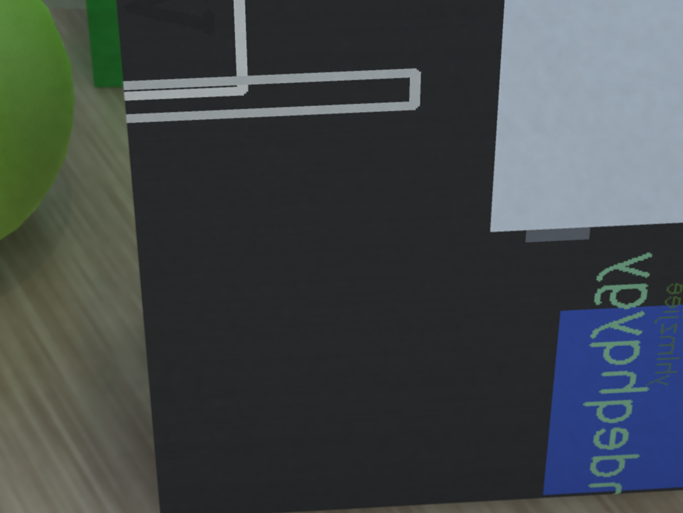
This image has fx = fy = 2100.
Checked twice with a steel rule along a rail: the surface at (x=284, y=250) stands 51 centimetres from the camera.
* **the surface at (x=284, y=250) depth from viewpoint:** 51 centimetres.
